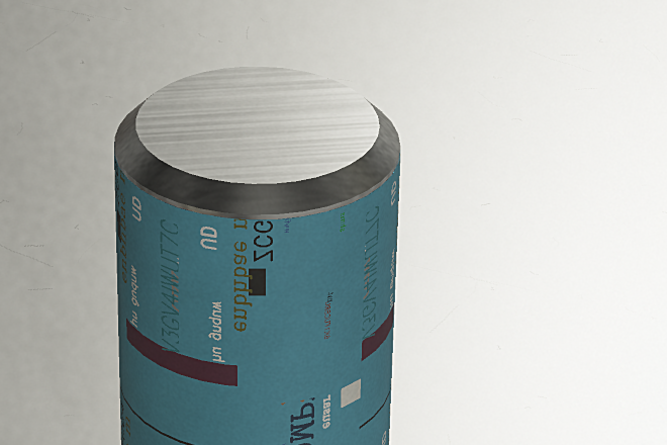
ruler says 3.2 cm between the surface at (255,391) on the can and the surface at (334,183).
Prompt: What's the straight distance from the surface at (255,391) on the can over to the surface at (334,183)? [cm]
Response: 3.2 cm

